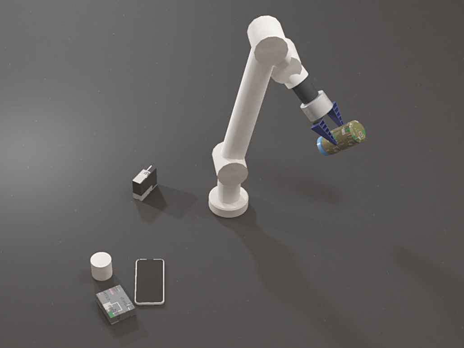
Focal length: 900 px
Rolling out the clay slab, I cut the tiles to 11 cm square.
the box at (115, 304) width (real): 7 cm
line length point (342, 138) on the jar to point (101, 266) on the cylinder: 73 cm
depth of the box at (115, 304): 226 cm
